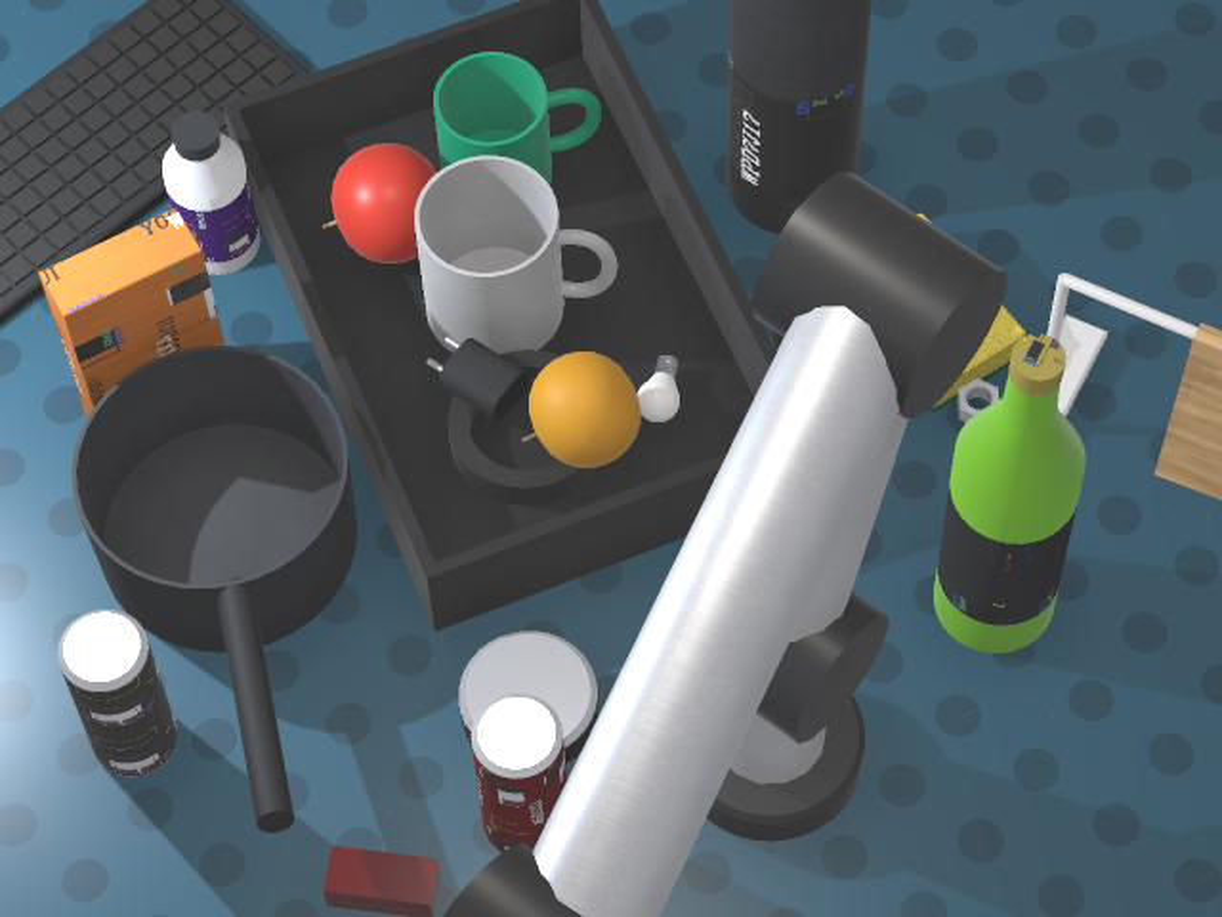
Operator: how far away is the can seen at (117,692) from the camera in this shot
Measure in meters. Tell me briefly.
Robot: Its depth is about 1.91 m.
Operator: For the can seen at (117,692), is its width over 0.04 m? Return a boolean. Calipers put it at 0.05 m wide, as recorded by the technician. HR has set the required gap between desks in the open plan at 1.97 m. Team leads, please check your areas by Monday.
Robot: true
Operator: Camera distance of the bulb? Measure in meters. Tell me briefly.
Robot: 2.11 m from the camera.
